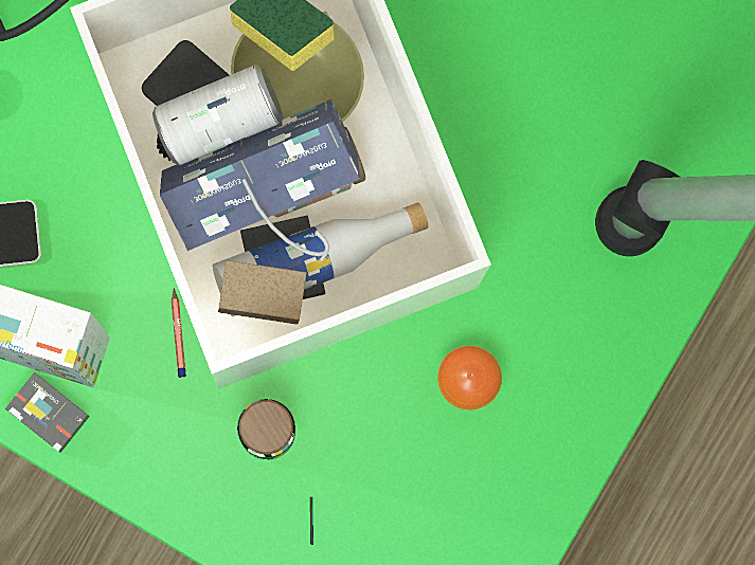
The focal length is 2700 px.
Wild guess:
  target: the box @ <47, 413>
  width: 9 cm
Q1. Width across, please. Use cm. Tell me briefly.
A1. The physical width of the box @ <47, 413> comes out to 5 cm.

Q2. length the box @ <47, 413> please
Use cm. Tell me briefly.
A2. The longest visible dimension of the box @ <47, 413> is 8 cm.

